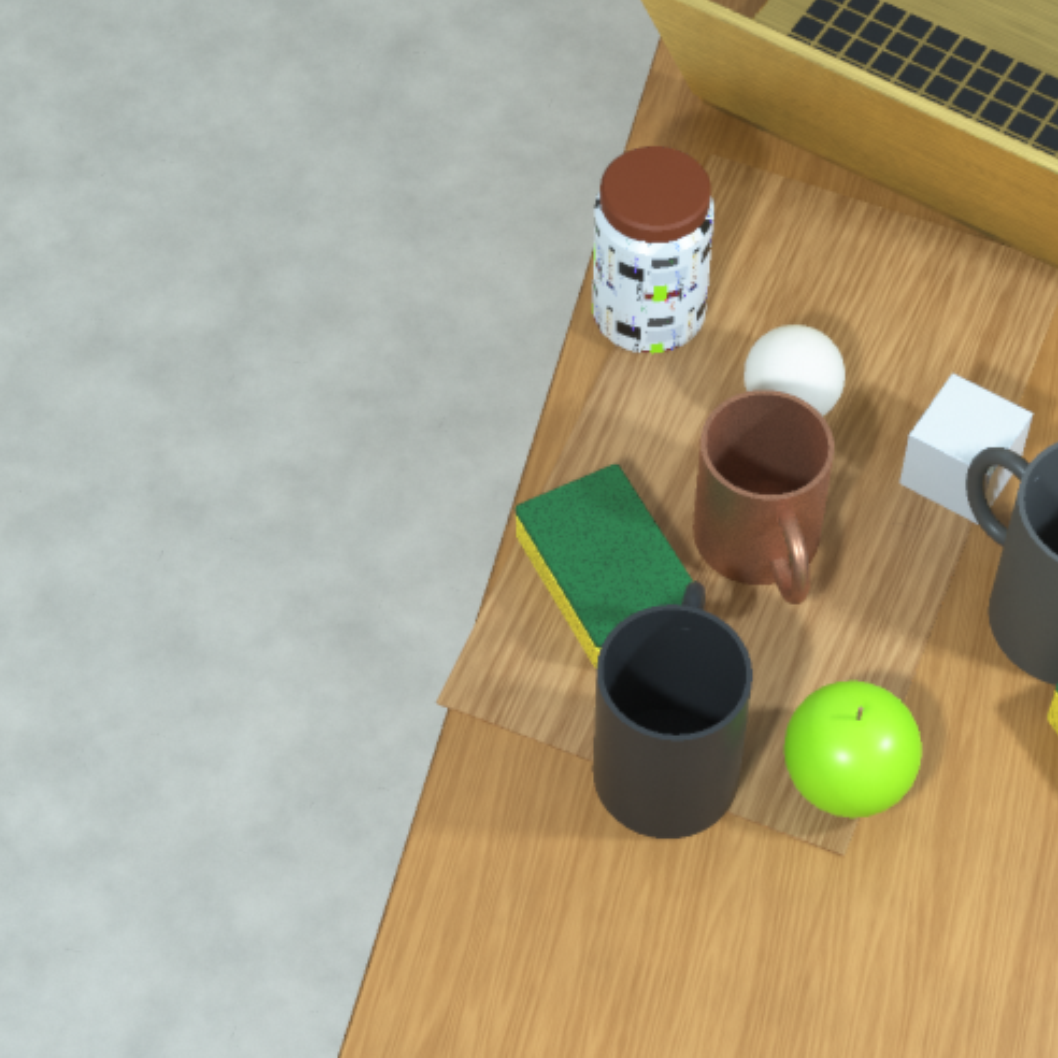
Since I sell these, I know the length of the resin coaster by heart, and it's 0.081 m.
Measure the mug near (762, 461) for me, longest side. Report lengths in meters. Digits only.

0.11

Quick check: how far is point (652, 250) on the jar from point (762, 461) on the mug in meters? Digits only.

0.13

